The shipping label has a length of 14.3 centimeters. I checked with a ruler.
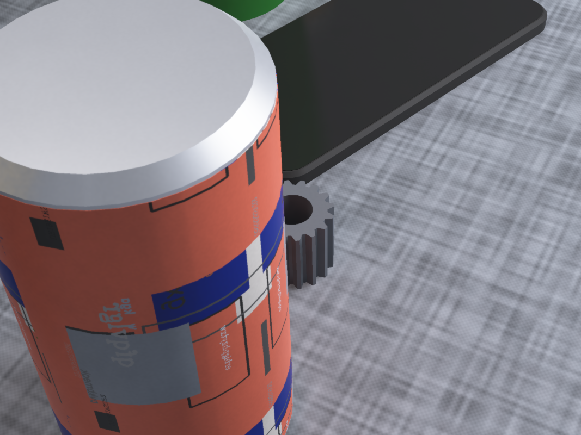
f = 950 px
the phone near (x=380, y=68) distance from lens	36.7 centimeters
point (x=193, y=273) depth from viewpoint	18.5 centimeters
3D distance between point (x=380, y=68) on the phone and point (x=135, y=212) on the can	21.6 centimeters
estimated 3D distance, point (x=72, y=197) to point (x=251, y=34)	5.5 centimeters
